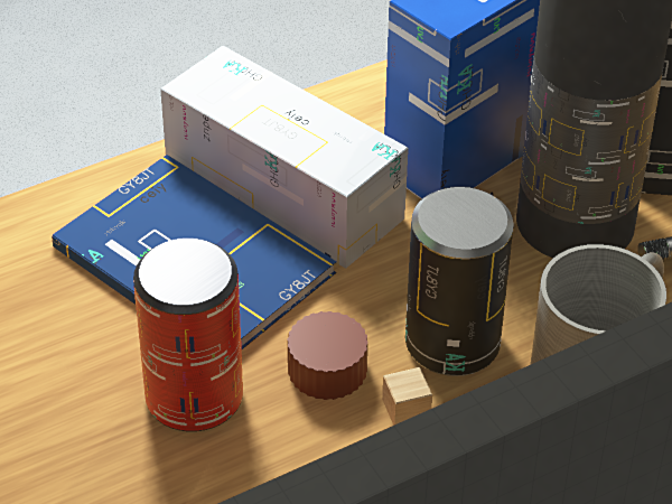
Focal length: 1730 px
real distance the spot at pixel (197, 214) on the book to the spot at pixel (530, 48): 10.8 inches.
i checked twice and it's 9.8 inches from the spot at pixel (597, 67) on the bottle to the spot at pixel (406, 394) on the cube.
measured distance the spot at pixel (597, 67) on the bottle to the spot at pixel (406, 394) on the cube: 9.8 inches.
